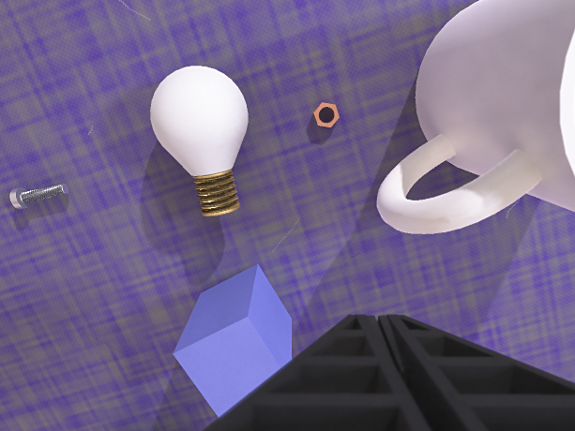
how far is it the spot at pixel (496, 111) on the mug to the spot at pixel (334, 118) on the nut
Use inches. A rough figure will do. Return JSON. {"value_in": 3}
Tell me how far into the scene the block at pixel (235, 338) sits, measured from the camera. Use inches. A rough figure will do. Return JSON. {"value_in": 6}
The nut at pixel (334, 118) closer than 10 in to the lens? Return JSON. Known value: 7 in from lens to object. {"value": true}
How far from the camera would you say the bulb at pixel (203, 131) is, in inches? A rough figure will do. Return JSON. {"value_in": 6}
